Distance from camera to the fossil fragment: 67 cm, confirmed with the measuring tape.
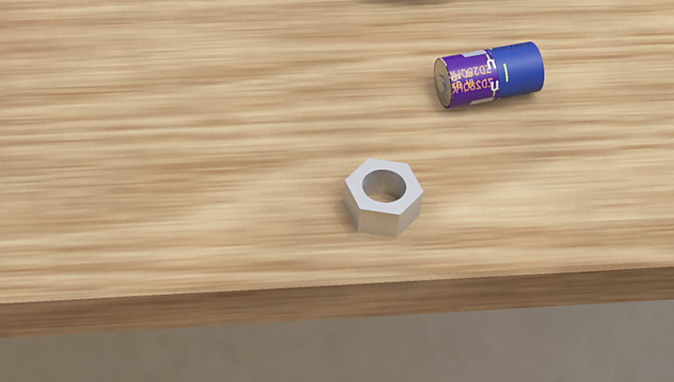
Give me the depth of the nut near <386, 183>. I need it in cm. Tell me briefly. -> Roughly 72.3 cm from the viewpoint.
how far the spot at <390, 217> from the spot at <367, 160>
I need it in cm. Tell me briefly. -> They're about 3.4 cm apart.
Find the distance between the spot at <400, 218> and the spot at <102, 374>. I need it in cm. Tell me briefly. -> Around 73.7 cm, point to point.
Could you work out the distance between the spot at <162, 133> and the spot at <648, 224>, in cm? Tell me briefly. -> 23.9 cm or so.
